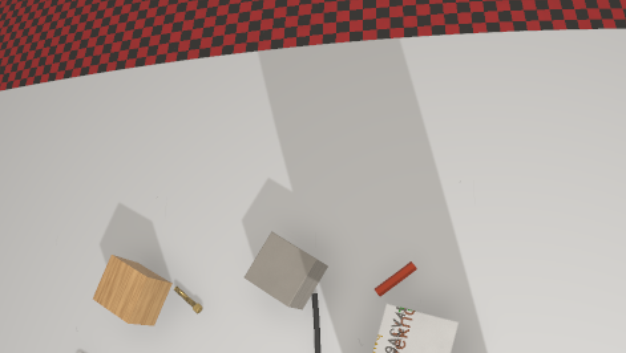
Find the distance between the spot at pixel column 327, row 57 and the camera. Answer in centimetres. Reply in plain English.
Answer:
Along the camera's viewing axis, the spot at pixel column 327, row 57 is 55.8 centimeters out.
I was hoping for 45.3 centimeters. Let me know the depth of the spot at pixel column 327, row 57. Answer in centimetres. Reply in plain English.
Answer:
The camera is separated from the spot at pixel column 327, row 57 by 55.8 centimeters.
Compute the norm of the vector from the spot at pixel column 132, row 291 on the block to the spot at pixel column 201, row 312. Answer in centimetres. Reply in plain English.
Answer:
The Euclidean distance from the spot at pixel column 132, row 291 on the block to the spot at pixel column 201, row 312 measures 7.4 centimeters.
